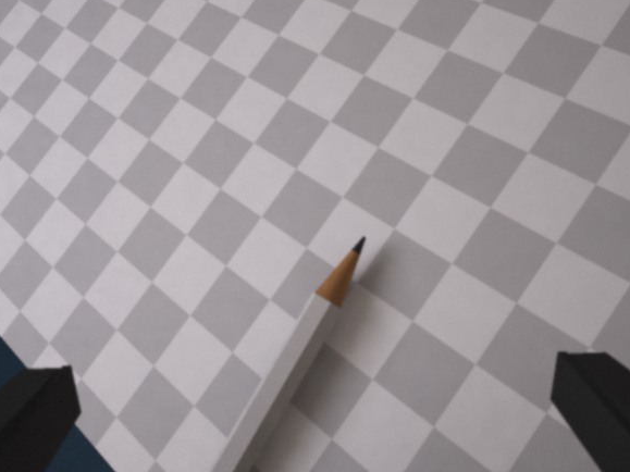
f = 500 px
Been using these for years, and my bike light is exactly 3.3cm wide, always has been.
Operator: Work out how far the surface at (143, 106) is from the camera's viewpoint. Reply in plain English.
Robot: That's 17.5cm.
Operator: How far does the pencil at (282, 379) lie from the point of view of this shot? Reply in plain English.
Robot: It's 12.4cm away.
